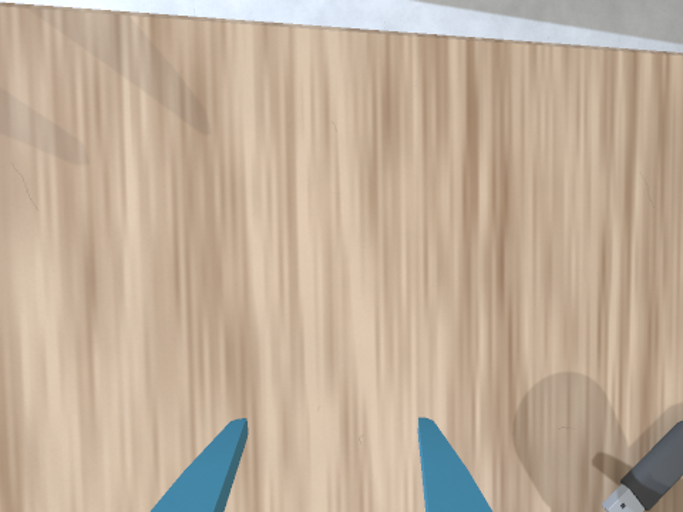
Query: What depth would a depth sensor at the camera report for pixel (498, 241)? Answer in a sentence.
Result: That's 19.5 cm.
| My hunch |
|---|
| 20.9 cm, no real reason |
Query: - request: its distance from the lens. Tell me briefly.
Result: 19.5 cm from the camera.
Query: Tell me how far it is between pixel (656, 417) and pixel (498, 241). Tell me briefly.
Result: roughly 10.1 cm
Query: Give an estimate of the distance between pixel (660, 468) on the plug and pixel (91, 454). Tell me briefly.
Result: Roughly 20.6 cm.
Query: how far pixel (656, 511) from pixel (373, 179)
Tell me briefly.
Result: Straight line: 17.8 cm.
